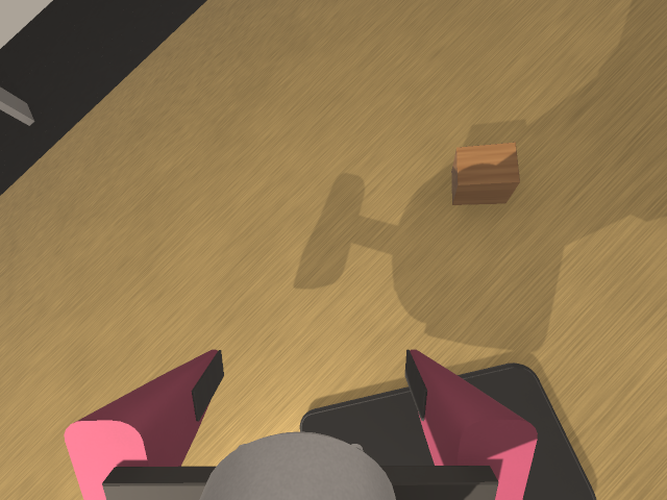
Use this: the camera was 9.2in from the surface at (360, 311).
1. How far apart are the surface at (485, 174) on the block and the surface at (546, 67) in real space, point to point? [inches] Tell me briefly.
6.2in
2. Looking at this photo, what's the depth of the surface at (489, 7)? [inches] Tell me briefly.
The camera is 11.8in from the surface at (489, 7).
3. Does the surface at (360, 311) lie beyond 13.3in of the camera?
No.
